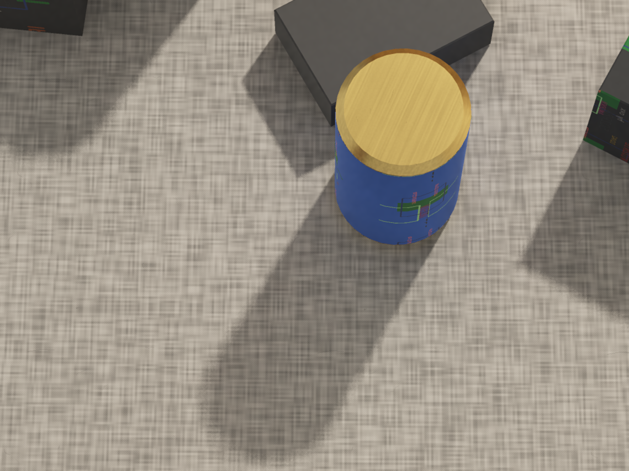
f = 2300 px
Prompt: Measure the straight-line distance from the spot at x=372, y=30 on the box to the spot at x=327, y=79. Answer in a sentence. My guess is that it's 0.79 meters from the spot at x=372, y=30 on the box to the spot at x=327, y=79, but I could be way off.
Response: Going straight from the spot at x=372, y=30 on the box to the spot at x=327, y=79 covers 0.037 meters.

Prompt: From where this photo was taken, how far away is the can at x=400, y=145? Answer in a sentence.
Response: The can at x=400, y=145 has a depth from the camera of 1.106 meters.

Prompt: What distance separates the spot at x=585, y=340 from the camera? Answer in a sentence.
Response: The camera sees the spot at x=585, y=340 at a depth of 1.202 meters.

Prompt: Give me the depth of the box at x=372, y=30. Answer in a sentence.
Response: Along the camera's viewing axis, the box at x=372, y=30 is 1.219 meters out.

